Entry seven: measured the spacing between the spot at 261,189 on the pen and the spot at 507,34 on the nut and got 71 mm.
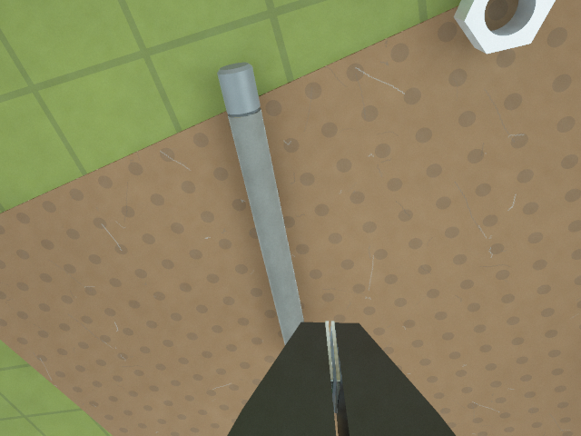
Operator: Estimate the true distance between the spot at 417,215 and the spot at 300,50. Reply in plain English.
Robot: I get 62 mm.
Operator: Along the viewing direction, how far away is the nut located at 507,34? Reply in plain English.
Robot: It's 91 mm away.
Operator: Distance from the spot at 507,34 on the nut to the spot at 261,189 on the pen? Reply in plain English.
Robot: It's 71 mm.
